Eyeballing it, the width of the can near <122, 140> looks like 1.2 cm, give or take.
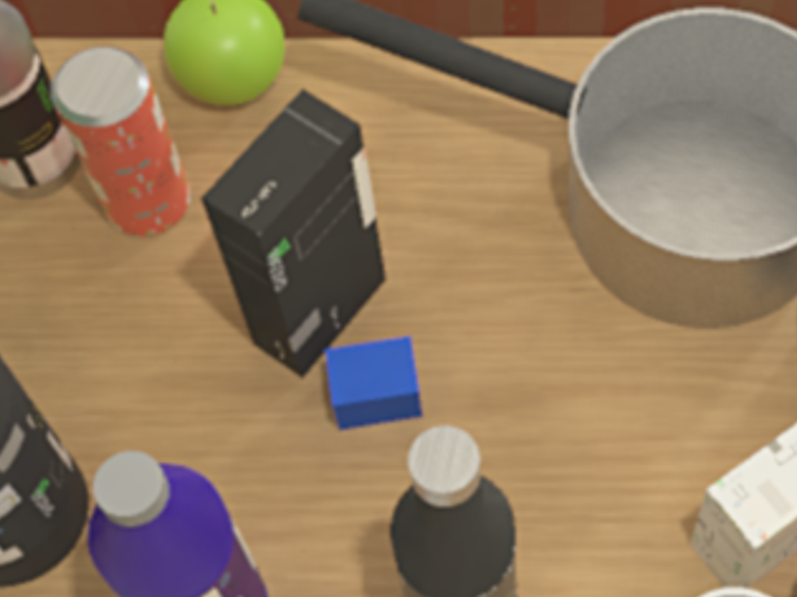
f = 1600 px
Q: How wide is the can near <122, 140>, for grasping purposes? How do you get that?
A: Distance ≈ 90.2 cm
Edge pixels: (81, 161), (163, 122)
Size in the image = √((163 − 81)² + (161 − 122)²) = 91 px
True size = distance × size in the image ÷ focal length = 90.2 × 91 ÷ 1600 = 5.1 cm
